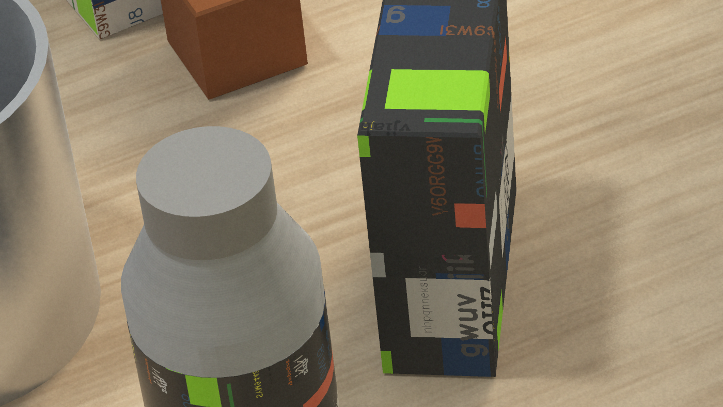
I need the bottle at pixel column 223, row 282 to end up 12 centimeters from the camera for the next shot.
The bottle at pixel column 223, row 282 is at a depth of 53 centimeters.
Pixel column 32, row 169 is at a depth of 60 centimeters.
